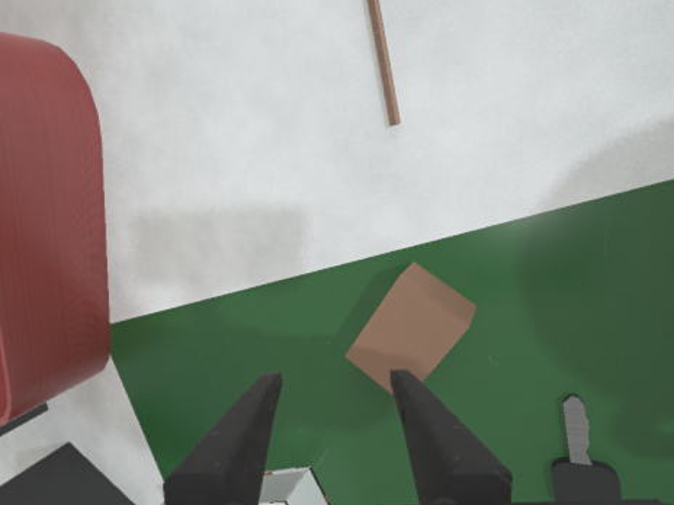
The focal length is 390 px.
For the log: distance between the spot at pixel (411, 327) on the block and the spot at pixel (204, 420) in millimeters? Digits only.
178
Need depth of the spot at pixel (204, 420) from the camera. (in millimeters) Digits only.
258
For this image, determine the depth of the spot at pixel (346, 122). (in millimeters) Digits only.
164
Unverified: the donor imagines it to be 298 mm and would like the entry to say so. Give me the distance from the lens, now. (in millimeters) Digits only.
164
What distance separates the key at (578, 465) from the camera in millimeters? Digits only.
153
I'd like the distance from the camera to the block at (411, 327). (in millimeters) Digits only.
151
